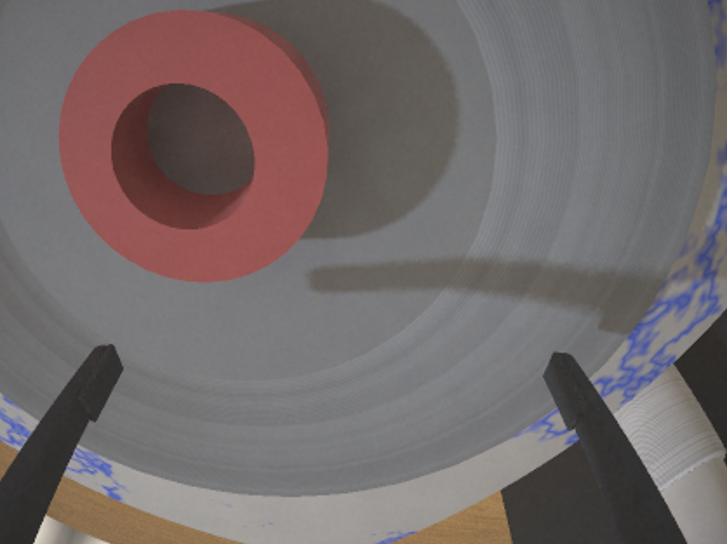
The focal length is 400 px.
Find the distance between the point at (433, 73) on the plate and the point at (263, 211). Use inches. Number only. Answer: 2
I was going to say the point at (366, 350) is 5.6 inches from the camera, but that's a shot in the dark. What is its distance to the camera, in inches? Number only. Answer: 5.2
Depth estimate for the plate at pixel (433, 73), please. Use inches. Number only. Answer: 3.3
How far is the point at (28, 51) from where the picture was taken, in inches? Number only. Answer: 2.7
